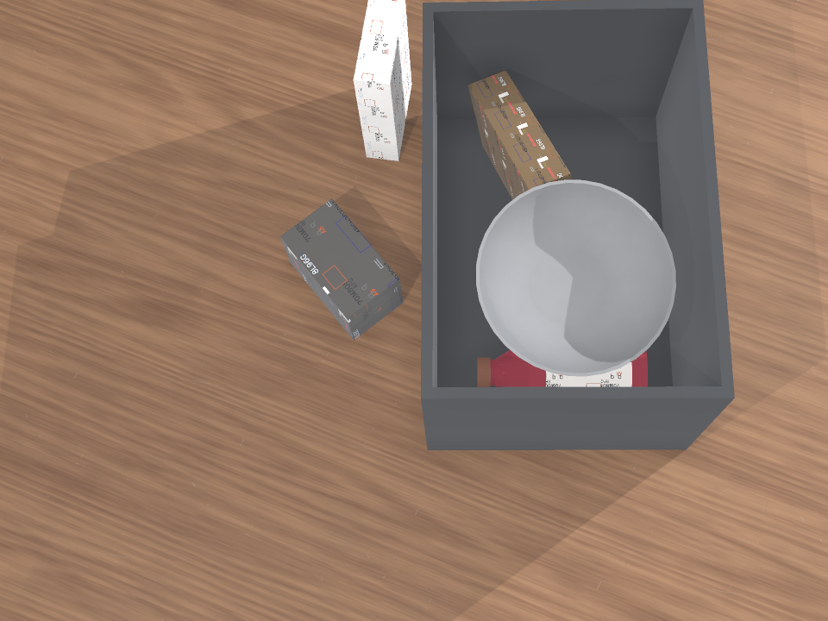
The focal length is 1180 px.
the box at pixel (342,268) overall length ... 0.128 m
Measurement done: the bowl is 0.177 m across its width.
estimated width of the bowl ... 0.177 m
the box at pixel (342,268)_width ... 0.076 m
